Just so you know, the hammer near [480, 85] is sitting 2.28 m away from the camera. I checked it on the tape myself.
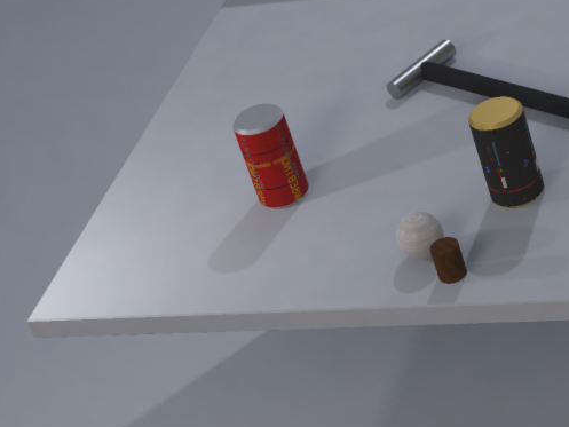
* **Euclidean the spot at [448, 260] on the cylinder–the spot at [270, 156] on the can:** 0.25 m
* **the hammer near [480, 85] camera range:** 2.28 m
